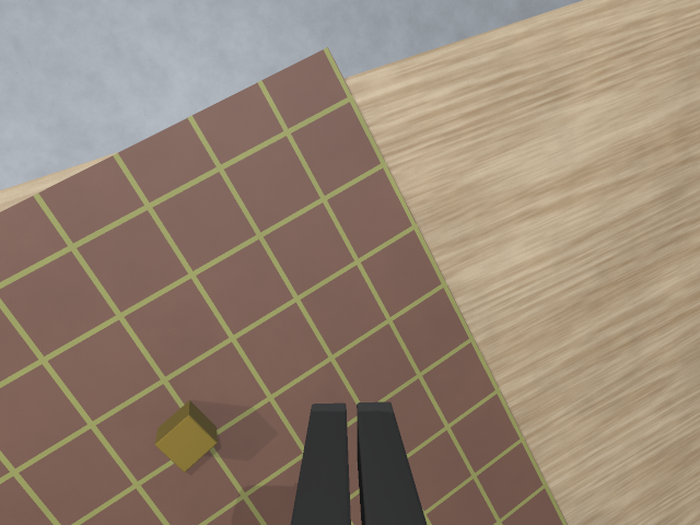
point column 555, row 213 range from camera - 36.2 centimeters
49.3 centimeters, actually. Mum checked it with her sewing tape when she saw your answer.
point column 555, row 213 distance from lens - 49.3 centimeters
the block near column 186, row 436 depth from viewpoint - 37.8 centimeters
